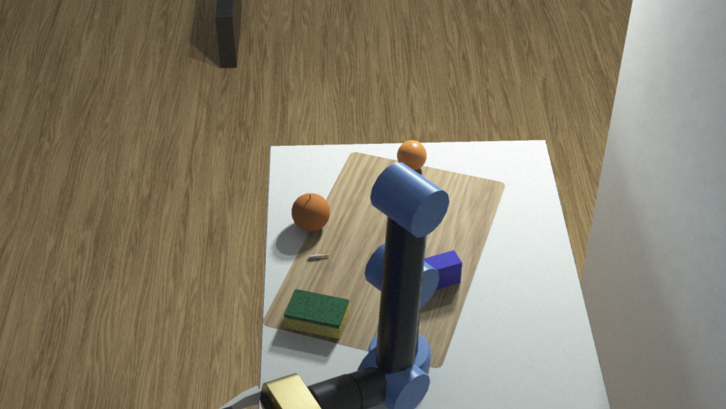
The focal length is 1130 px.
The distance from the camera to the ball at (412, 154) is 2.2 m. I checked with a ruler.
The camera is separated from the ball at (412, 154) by 2.2 m.
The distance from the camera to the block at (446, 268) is 2 m.
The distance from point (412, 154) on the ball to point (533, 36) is 2.2 m.
